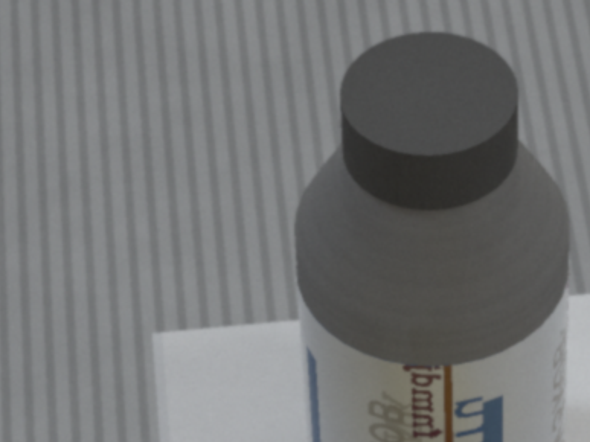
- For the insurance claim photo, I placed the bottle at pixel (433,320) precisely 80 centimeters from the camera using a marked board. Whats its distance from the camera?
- 80 centimeters.
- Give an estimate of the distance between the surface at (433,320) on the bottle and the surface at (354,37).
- Approximately 171 centimeters.
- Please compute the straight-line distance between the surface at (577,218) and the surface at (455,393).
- Approximately 156 centimeters.
